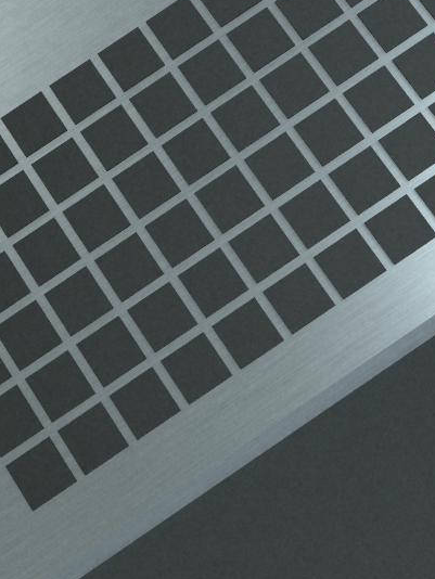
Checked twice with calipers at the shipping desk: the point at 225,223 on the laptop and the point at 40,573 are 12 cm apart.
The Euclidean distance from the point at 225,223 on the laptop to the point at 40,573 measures 12 cm.
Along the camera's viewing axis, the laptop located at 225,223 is 36.5 cm out.
